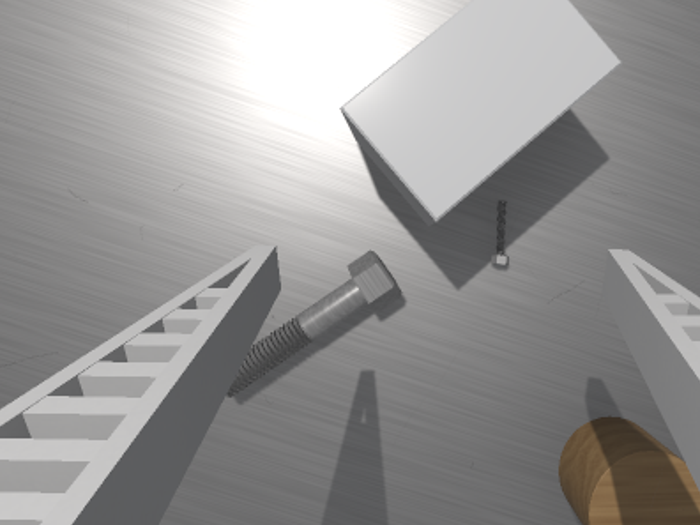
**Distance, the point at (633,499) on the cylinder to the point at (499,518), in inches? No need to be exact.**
2

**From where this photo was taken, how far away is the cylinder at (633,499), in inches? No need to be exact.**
7

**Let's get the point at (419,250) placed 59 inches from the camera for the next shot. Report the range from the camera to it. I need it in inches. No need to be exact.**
8

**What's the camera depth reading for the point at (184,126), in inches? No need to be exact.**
9

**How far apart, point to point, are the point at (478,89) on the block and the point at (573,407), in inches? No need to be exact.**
5

